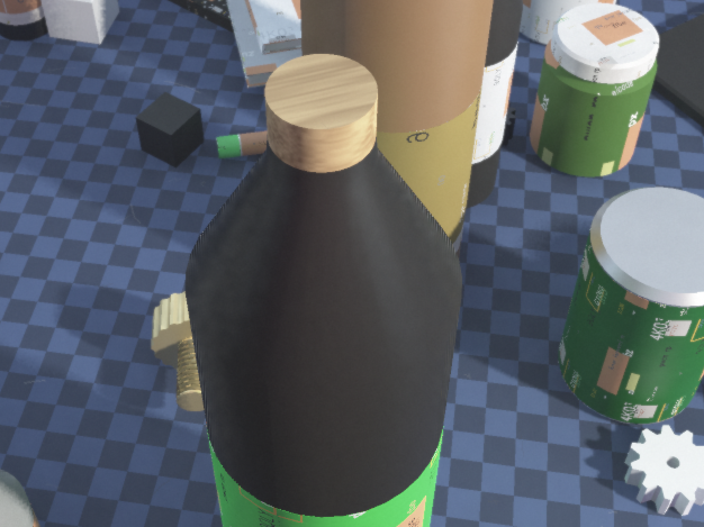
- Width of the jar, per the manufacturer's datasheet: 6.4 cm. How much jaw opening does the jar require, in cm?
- 6.4cm.
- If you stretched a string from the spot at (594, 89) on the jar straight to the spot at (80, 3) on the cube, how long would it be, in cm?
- 35.8cm.
